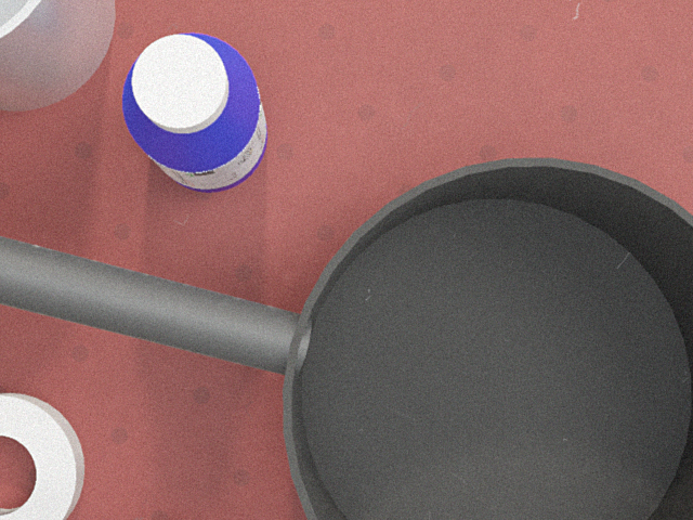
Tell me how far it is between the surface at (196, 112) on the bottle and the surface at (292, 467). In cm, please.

12.3cm

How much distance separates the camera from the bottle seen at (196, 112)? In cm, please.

41.3cm

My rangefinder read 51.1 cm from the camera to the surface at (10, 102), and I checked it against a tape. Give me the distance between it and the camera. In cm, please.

51.1cm

